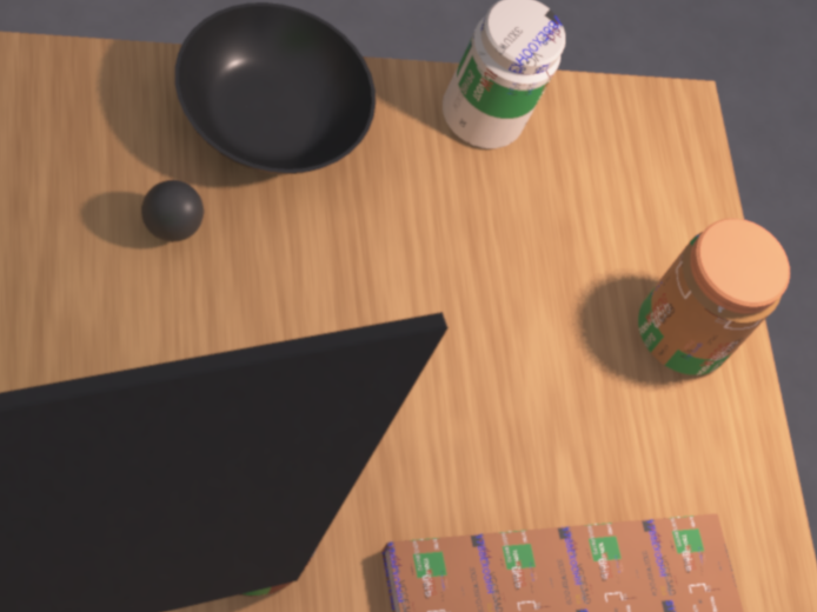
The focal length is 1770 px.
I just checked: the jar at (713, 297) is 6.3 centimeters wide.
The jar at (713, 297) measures 6.3 centimeters across.
